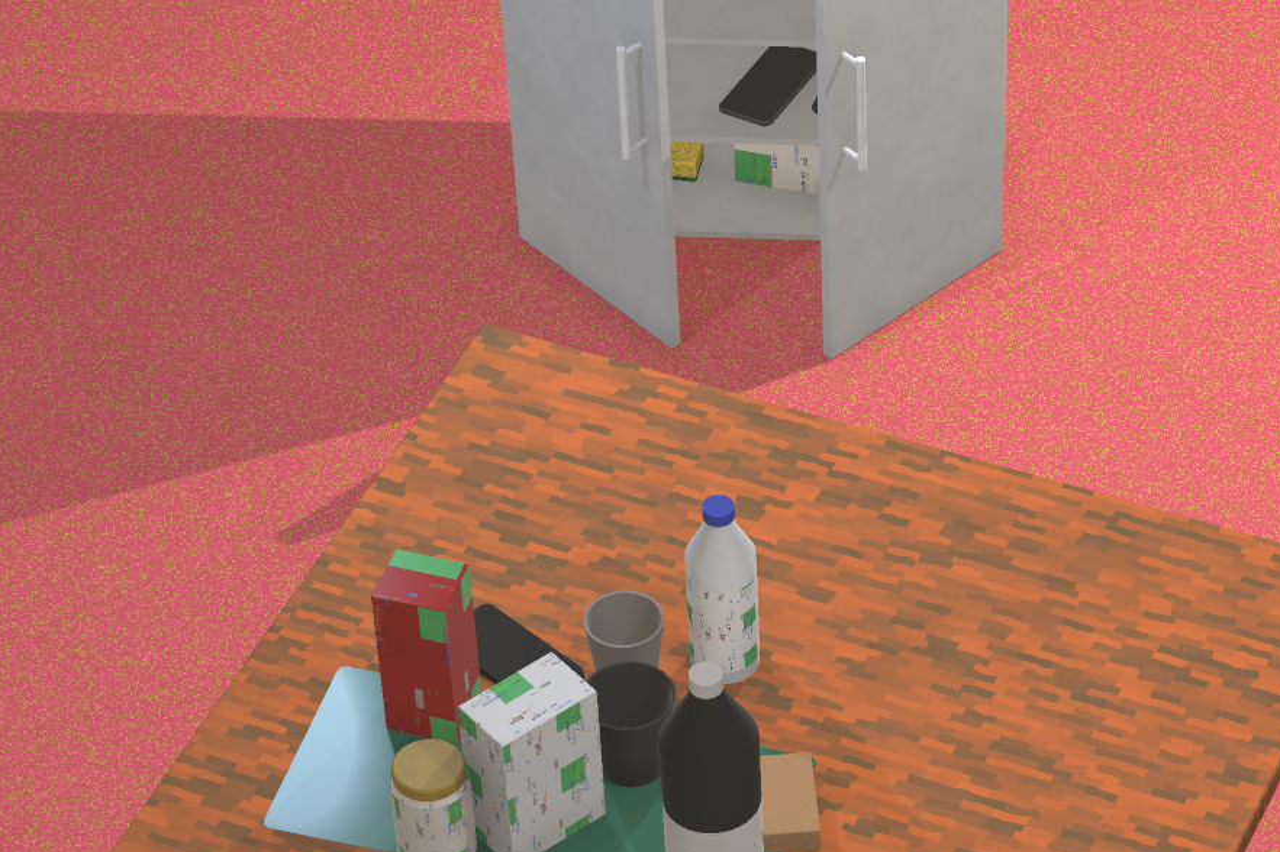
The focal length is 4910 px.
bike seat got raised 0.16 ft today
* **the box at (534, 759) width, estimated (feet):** 0.4
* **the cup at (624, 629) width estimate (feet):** 0.2
